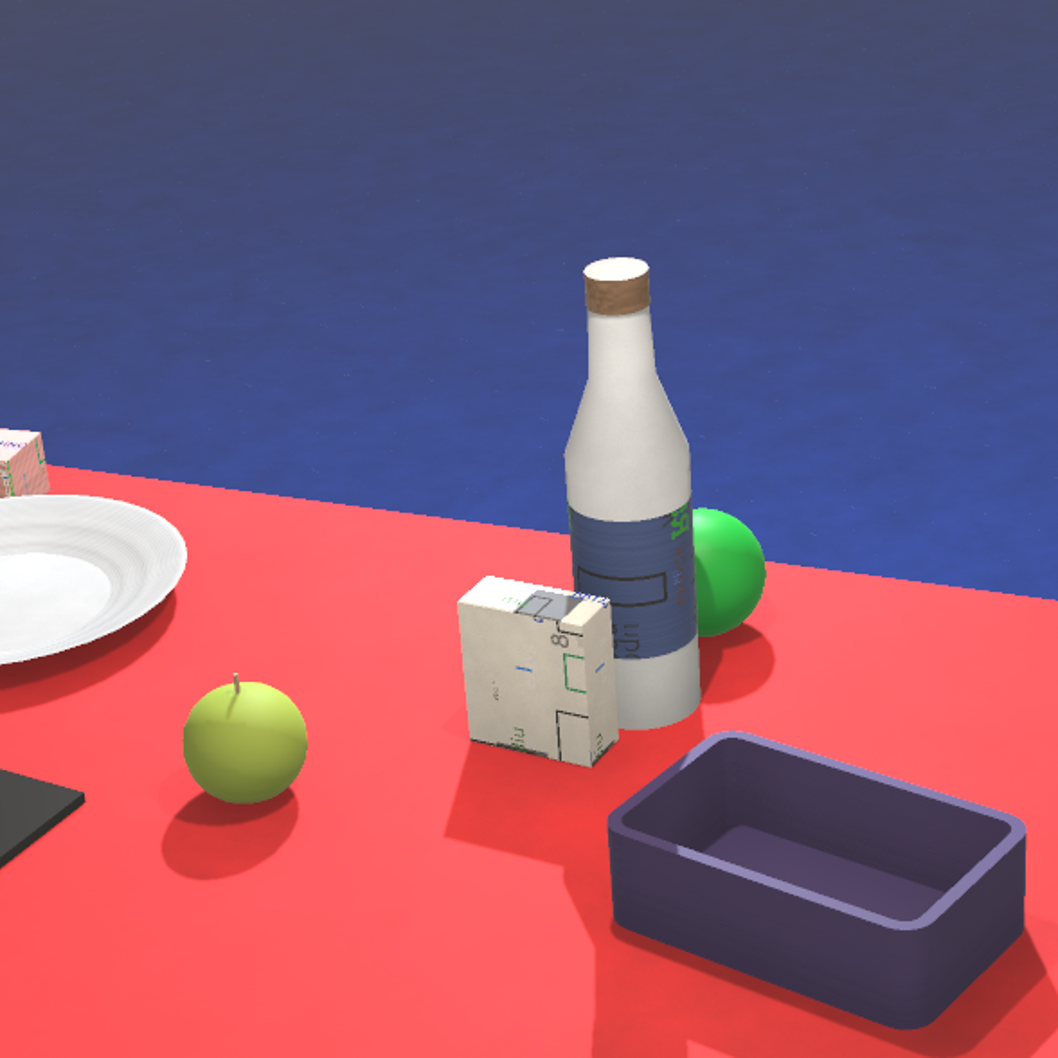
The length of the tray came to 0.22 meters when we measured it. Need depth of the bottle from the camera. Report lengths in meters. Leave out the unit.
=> 1.58
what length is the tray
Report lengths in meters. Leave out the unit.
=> 0.22
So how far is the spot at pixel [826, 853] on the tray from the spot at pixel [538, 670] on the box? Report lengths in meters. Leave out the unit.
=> 0.21
